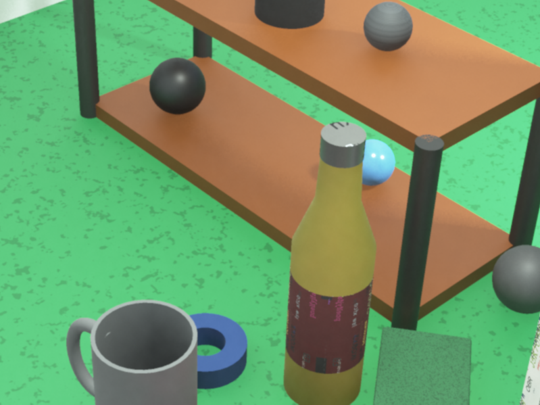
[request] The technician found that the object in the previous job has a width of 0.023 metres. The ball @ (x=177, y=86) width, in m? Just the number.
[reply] 0.055
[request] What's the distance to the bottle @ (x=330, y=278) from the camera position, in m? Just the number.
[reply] 0.817
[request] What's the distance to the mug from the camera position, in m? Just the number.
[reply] 0.853
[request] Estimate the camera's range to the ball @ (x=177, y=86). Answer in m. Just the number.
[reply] 1.158
